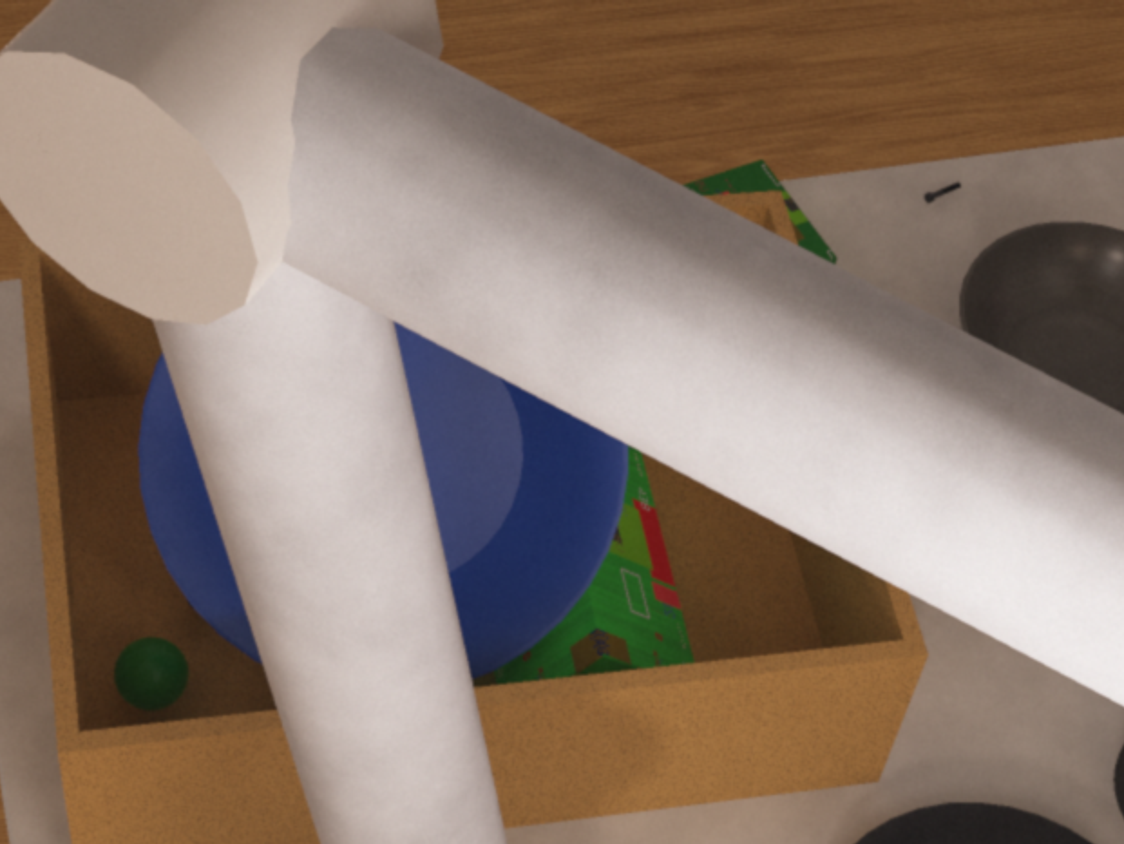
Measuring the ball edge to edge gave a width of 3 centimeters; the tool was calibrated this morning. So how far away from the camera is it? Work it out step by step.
Physical size ~ 3.0 cm (your figure)
Edges: (114, 673), (187, 673)
Size in the image = 187 - 114 = 73 px
Focal length ~ 2410 px
Depth = focal length * physical size / size in the image = 2410 * 3.0 / 73 = 99.0 cm
